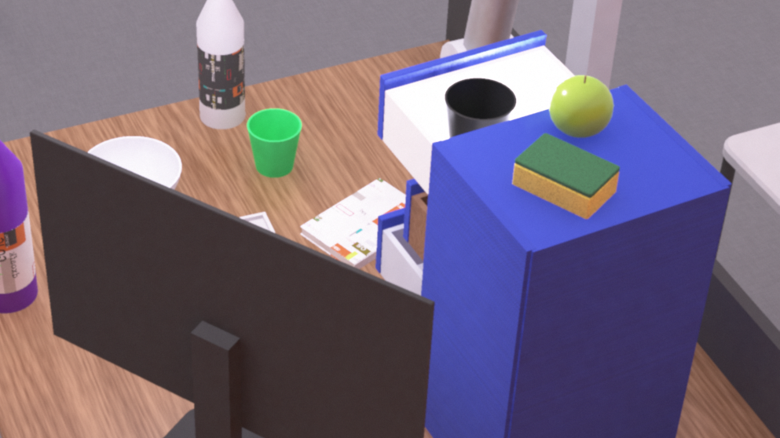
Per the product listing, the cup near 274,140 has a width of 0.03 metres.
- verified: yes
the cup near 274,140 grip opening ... 0.03 metres
